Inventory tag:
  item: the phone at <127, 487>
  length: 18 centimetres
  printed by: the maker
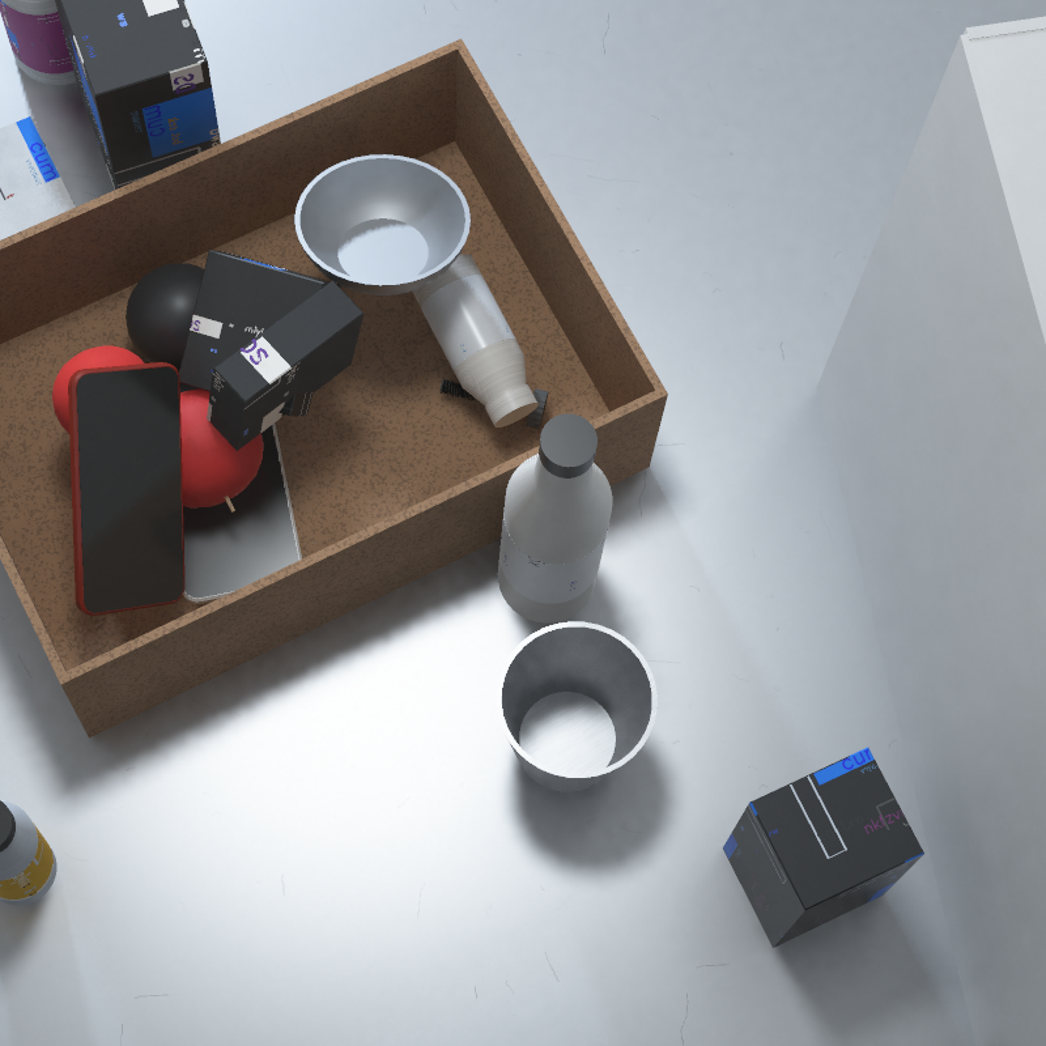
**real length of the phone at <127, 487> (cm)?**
Based on your figure, 18 centimetres.

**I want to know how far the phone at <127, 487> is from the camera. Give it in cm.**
That's 177 centimetres.

